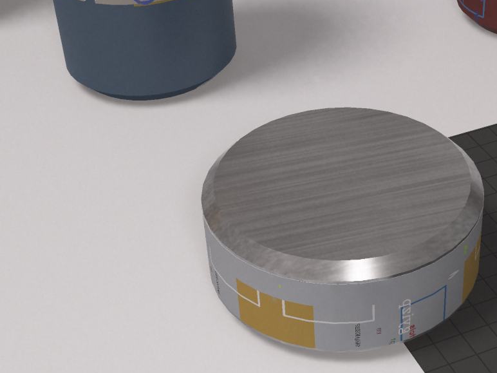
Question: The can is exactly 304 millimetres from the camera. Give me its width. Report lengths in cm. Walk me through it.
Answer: Distance = 30.4 cm (from the question)
Edge pixels: (205, 229), (481, 229)
Span in pixels = 481 − 205 = 276 px
Focal length ≈ 1050 px
Physical span = distance × span in pixels ÷ focal length = 30.4 × 276 ÷ 1050 = 8.0 cm
